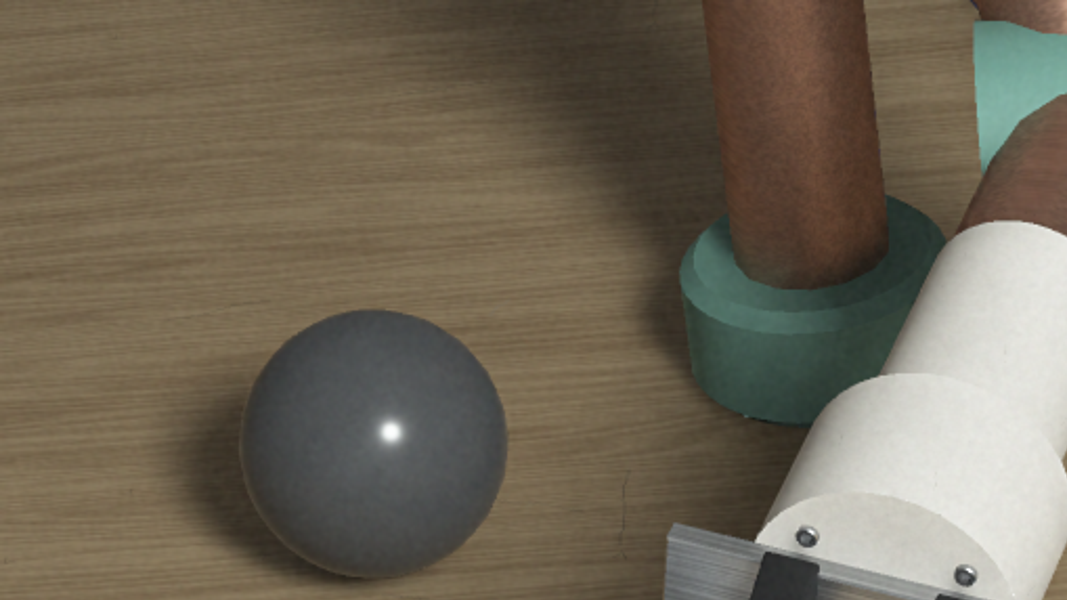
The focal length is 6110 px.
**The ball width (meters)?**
0.07 m.

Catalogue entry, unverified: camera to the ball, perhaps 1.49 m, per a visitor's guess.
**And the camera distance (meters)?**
1.48 m.

